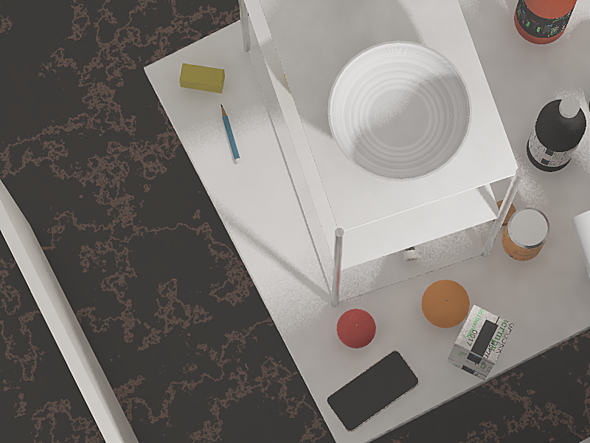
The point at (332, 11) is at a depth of 10.4 feet.
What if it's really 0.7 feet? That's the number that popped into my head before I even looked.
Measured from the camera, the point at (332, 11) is 10.4 feet away.
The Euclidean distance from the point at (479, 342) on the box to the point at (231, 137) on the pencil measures 1.9 feet.
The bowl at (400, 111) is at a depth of 10.3 feet.
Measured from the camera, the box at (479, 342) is 11.4 feet away.
